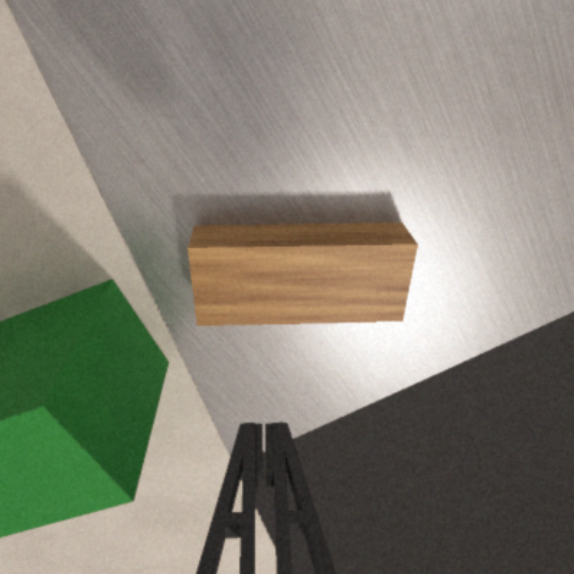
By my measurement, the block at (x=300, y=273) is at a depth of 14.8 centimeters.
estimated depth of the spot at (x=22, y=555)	25.5 centimeters
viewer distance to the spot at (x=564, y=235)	16.8 centimeters
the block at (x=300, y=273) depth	14.8 centimeters
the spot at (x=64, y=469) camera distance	12 centimeters
